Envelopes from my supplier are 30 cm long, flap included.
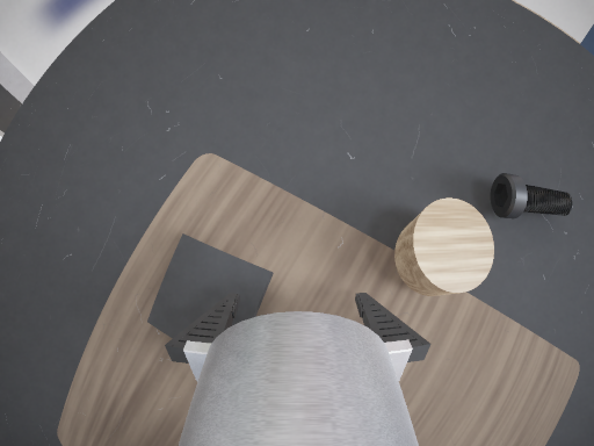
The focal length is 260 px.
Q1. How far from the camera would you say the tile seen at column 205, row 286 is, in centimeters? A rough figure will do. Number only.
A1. 15

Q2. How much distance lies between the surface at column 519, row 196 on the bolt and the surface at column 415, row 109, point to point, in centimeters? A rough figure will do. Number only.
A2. 11

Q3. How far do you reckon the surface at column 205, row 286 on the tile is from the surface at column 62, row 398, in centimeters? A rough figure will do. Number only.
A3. 20

